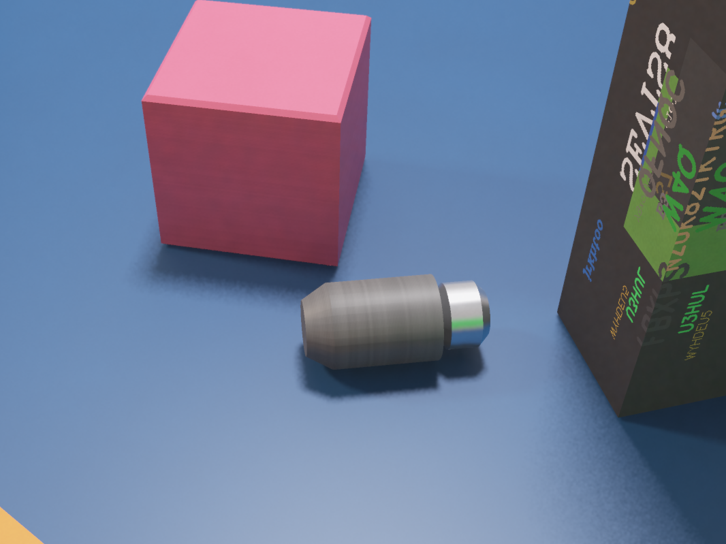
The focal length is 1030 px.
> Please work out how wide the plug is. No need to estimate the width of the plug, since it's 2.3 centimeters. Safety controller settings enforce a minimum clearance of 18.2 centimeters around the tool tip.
2.3 centimeters
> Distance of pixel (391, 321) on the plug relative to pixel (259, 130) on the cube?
6.4 centimeters
